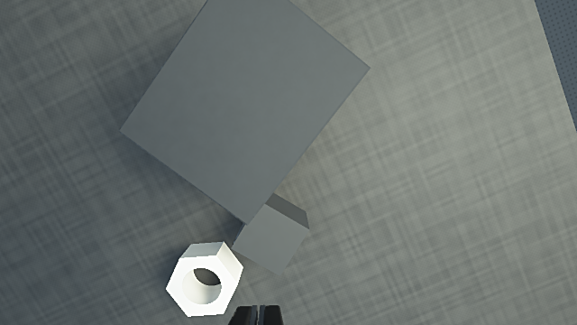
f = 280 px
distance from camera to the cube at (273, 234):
15 cm
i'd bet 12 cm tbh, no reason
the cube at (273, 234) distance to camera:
15 cm
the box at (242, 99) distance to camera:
10 cm
